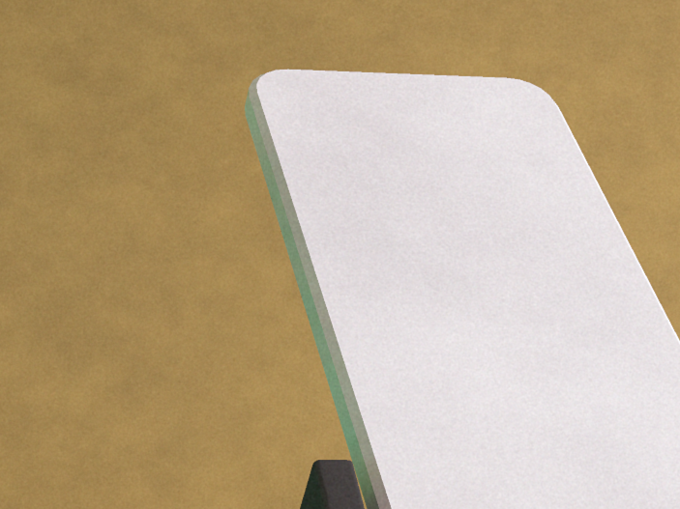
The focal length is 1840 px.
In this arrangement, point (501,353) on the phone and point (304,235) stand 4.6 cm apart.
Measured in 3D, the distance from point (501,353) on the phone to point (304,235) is 4.6 cm.
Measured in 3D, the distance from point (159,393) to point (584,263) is 124.2 cm.
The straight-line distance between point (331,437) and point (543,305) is 121.4 cm.
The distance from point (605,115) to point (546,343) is 145.2 cm.
